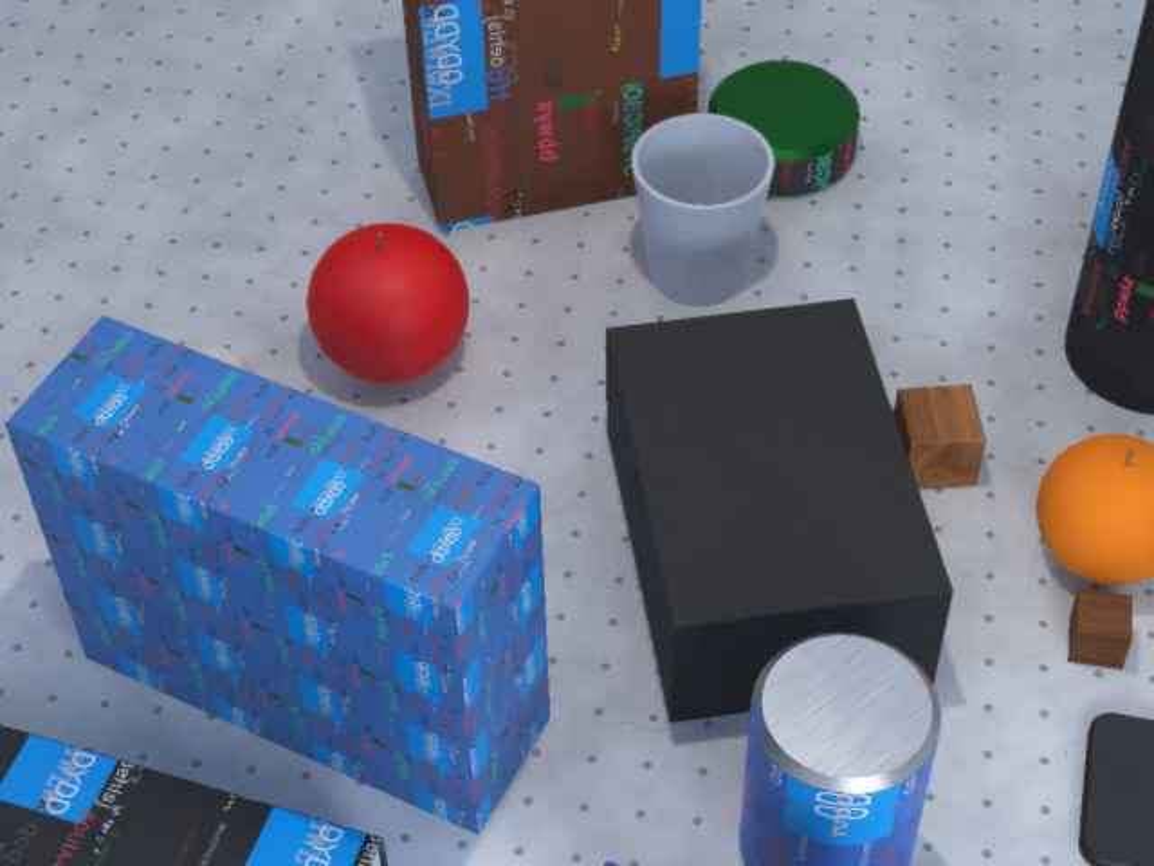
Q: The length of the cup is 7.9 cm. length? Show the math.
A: Real span = 7.9 cm (your figure)
So the length is 7.9 cm.
